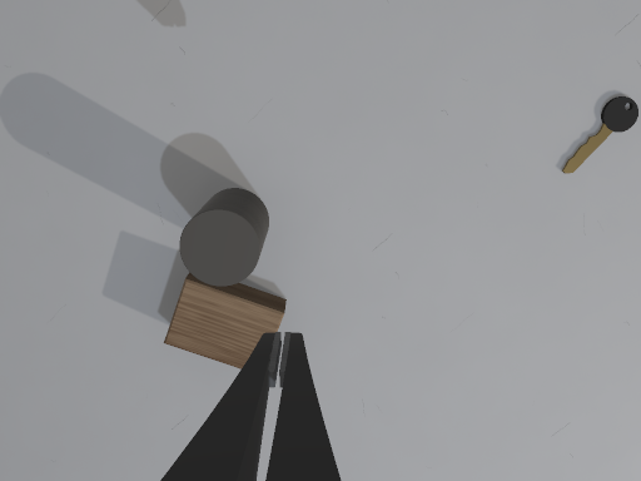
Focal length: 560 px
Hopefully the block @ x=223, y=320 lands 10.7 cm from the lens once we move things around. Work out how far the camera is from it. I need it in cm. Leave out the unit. 29.7
